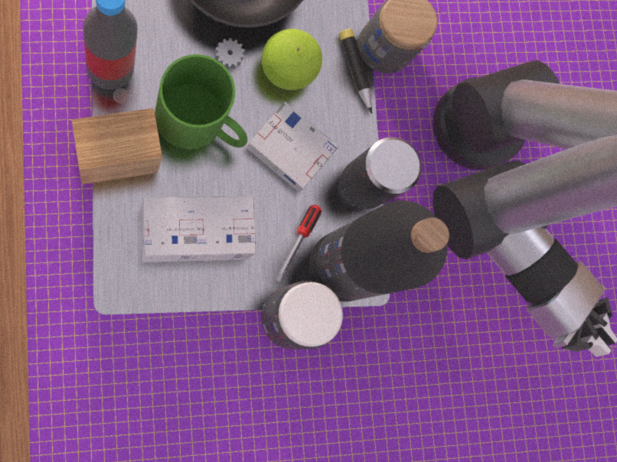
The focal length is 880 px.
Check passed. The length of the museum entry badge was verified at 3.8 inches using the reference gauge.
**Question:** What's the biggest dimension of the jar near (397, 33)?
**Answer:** 4.5 inches

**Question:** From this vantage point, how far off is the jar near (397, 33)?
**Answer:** 41.5 inches

